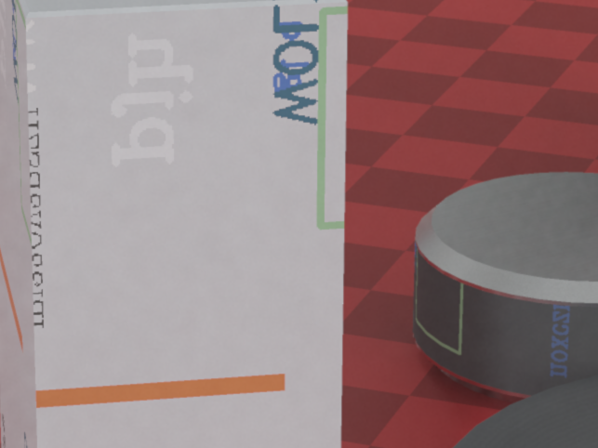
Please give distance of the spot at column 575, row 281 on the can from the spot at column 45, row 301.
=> approx. 20 centimetres
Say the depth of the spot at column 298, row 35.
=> approx. 53 centimetres
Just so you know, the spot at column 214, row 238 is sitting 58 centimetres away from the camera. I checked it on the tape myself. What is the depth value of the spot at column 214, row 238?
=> 58 centimetres
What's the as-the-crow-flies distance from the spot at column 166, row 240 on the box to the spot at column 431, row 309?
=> approx. 21 centimetres
